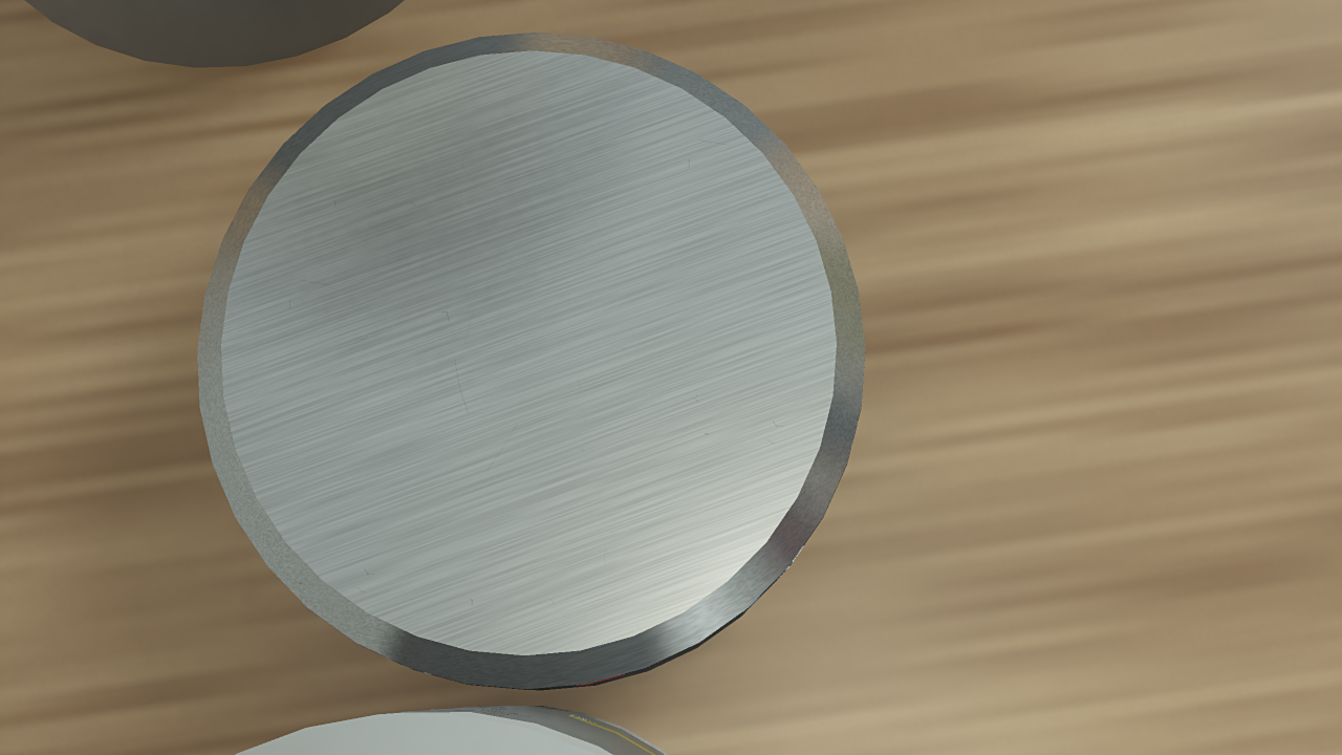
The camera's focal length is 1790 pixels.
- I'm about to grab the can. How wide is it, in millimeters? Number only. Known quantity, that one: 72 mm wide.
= 72
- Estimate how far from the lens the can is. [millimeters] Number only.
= 192
